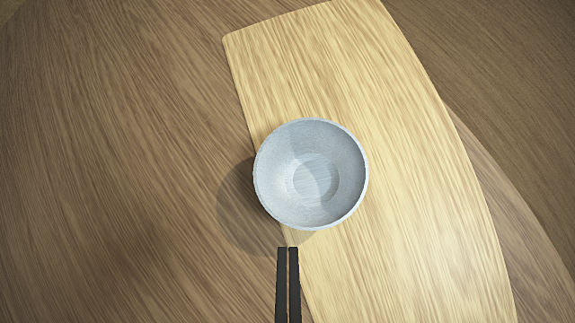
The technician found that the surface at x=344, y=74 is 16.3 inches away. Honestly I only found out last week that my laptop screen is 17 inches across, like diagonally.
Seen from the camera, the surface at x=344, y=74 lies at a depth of 16.3 inches.
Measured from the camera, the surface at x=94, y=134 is 17.6 inches away.
